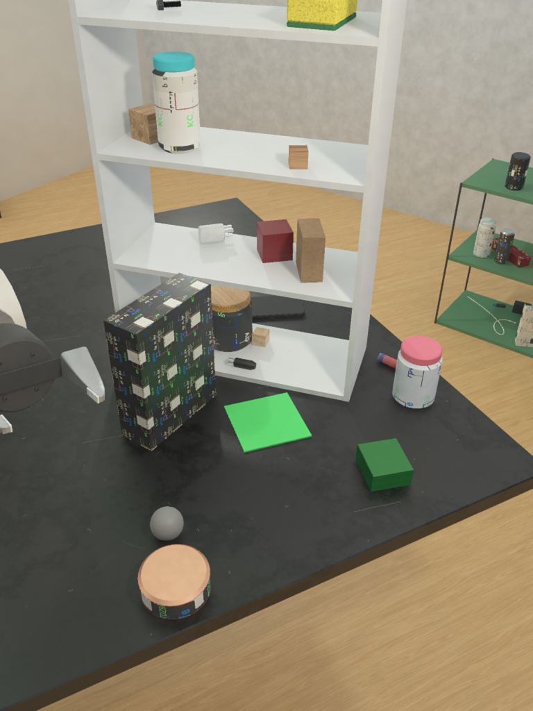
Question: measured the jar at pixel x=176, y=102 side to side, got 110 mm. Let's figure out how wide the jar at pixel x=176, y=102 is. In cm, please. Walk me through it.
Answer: Physical size ~ 11.0 cm, as given
There's nothing to calculate: the width is 11.0 cm.
